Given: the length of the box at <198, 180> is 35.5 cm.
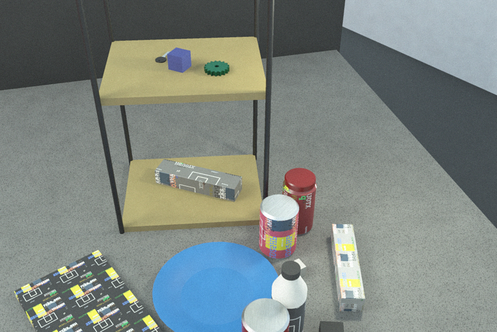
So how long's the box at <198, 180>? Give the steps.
True span = 35.5 cm (from the question)
There's nothing to calculate: the length is 35.5 cm.
